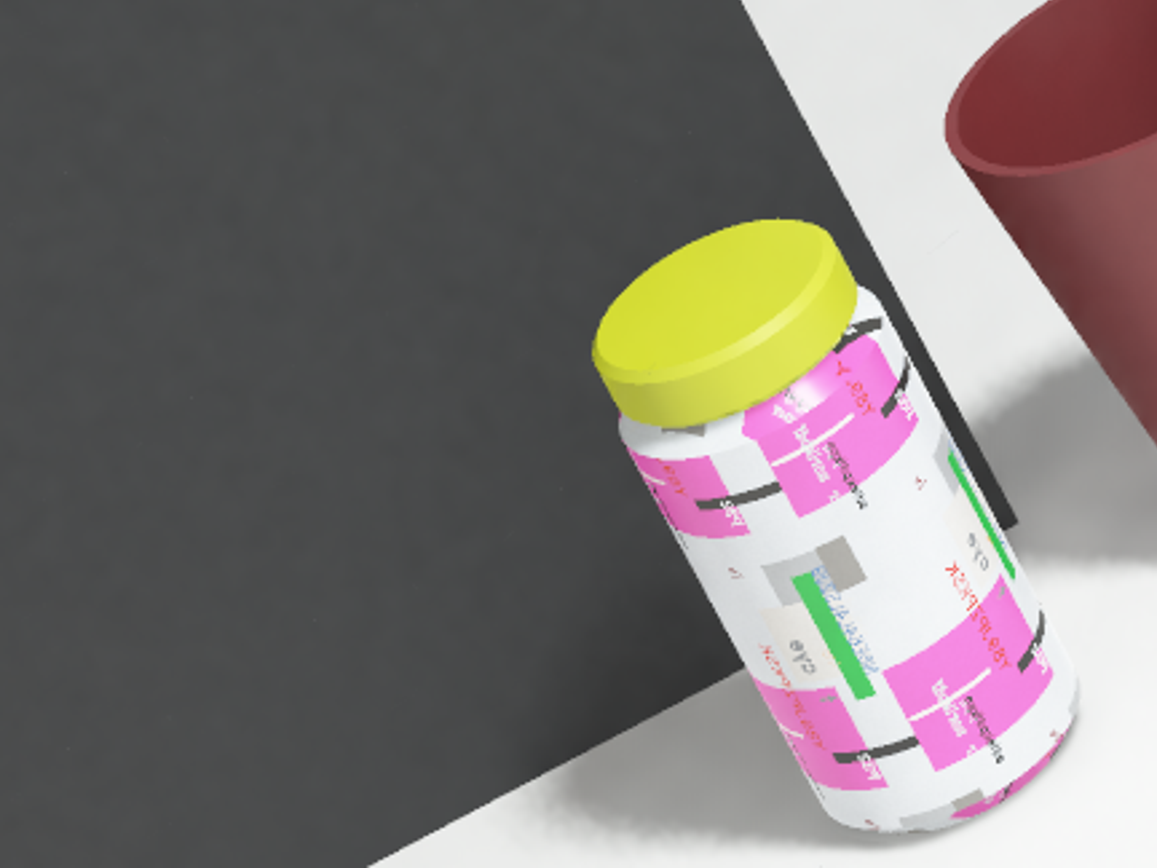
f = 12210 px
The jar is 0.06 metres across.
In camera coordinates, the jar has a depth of 2.52 metres.
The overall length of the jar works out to 0.13 metres.
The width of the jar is 0.06 metres.
